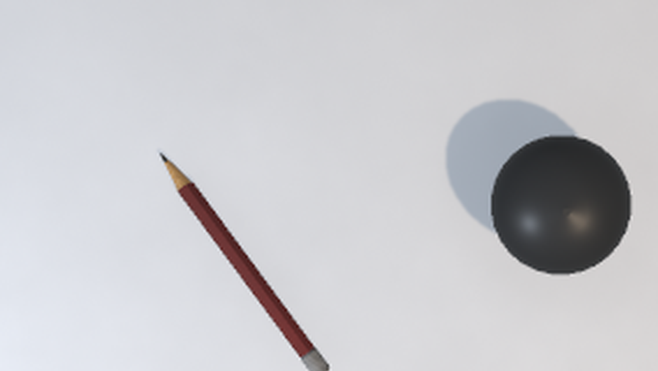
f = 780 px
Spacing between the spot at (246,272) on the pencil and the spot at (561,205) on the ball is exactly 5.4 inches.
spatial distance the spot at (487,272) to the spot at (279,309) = 3.5 inches
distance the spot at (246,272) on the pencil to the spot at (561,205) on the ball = 5.4 inches
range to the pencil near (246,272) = 13.1 inches
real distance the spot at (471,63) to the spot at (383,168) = 2.2 inches
